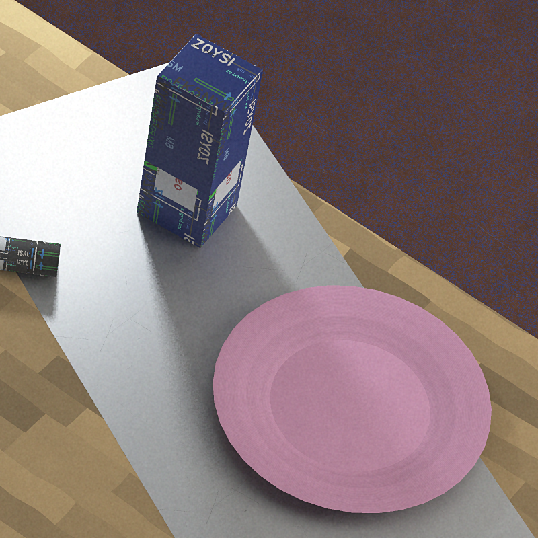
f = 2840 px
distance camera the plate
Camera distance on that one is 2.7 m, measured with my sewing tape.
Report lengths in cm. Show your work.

Distance from the camera ~ 270.0 cm, as given
Answer: 270.0 cm
